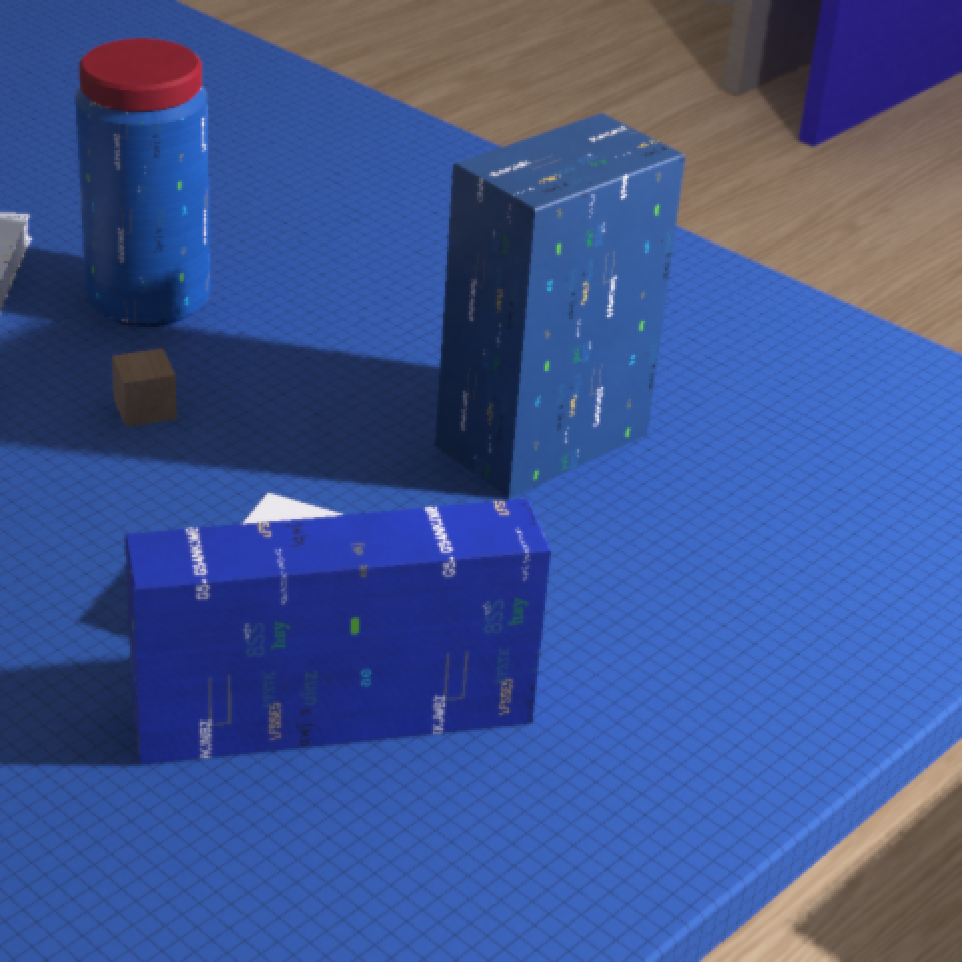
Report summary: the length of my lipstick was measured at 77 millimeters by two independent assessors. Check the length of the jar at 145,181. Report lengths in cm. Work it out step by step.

Depth ≈ 109.7 cm
Endpoints: (141, 38), (145, 325)
Size in the image = √((145 − 141)² + (325 − 38)²) = 287 px
Focal length ≈ 2020 px
Actual size = depth × size in the image ÷ focal length = 109.7 × 287 ÷ 2020 = 15.6 cm
